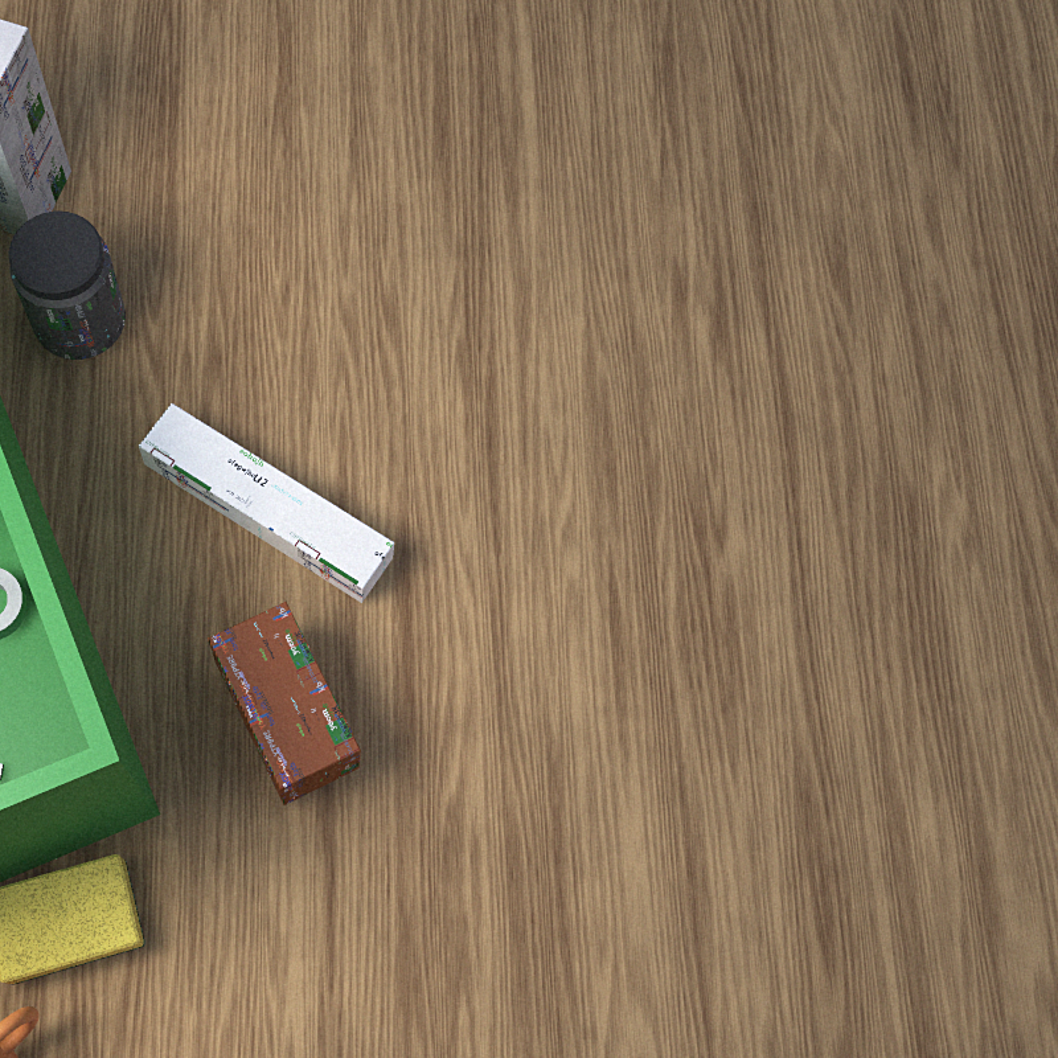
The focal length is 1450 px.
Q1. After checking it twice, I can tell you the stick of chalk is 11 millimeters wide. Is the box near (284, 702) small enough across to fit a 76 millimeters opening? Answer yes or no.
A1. Yes

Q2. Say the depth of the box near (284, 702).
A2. 1033 millimeters

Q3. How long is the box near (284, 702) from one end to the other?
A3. 129 millimeters

